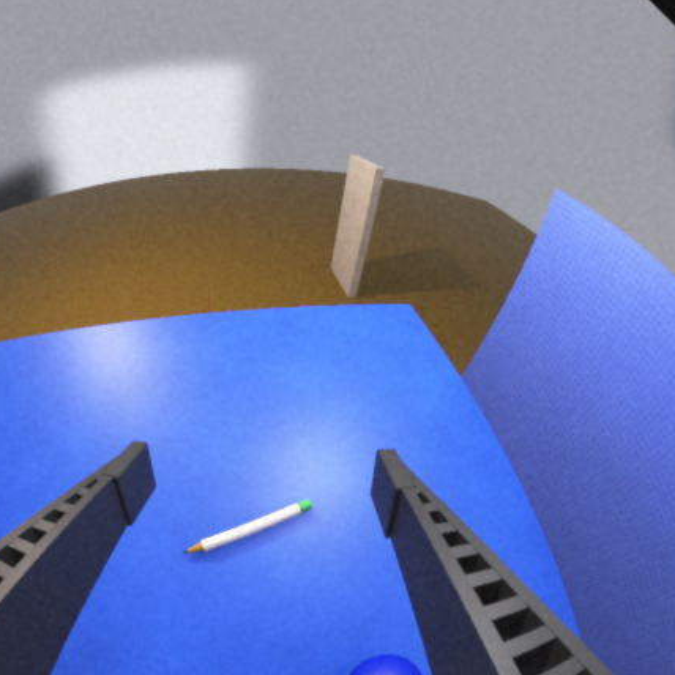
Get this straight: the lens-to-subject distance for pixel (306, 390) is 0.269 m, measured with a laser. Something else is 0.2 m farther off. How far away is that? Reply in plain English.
That would be 0.469 m.
